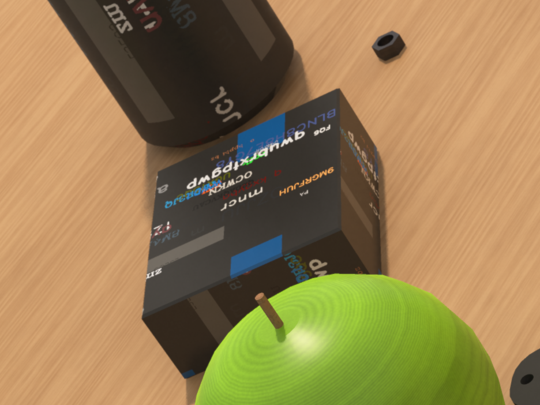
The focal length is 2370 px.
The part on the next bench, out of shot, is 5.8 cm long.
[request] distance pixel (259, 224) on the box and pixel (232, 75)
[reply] About 11.7 cm, straight-line.
